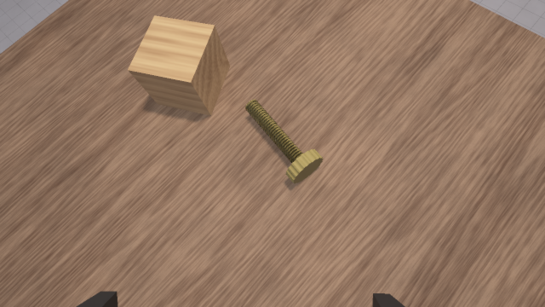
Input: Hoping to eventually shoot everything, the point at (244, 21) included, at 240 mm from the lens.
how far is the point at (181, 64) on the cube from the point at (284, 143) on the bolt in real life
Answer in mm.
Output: Roughly 96 mm.
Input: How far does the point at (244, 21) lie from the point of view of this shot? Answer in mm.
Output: Roughly 318 mm.
